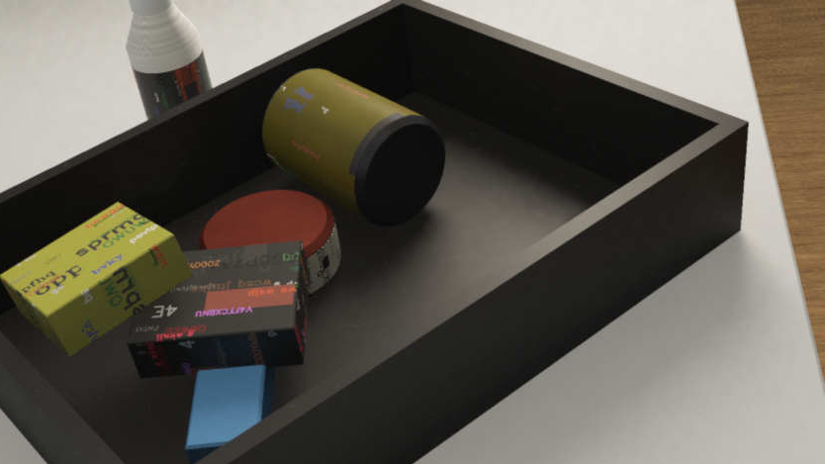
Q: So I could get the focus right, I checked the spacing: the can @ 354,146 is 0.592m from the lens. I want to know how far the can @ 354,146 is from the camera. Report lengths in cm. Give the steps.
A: Distance = 59.2 cm (given)
Answer: 59.2 cm
